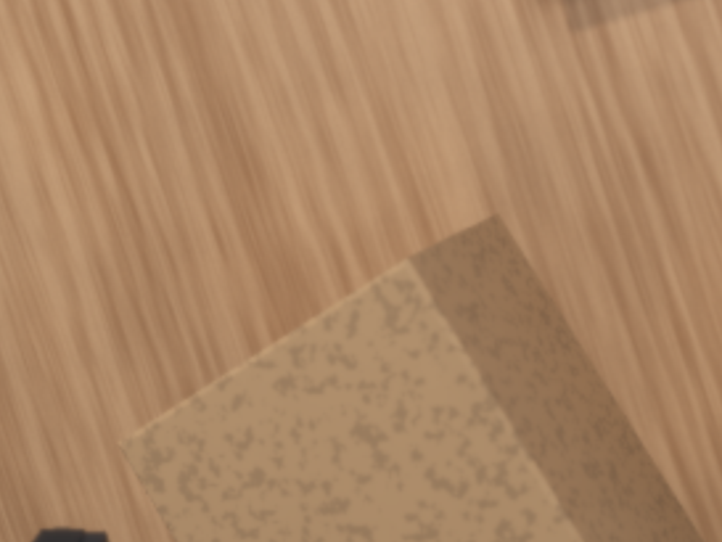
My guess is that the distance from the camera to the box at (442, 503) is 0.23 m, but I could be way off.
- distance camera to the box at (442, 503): 0.167 m.
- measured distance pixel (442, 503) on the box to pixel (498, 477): 0.009 m.
